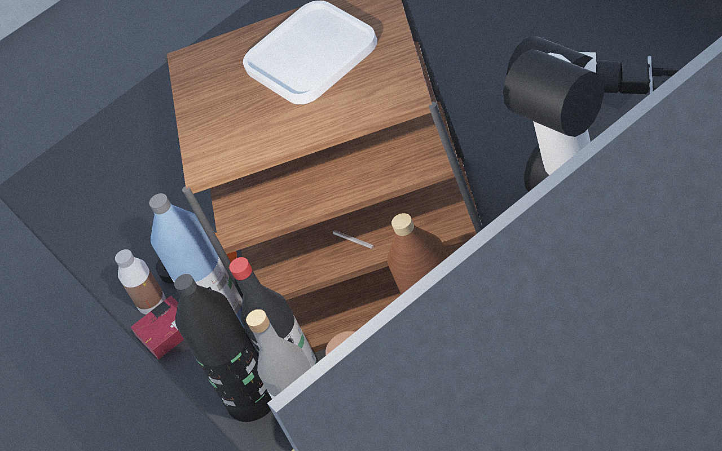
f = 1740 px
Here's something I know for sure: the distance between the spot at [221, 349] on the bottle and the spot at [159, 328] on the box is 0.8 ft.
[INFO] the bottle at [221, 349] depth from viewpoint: 6.8 ft
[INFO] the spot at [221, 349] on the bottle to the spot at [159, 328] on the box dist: 0.8 ft
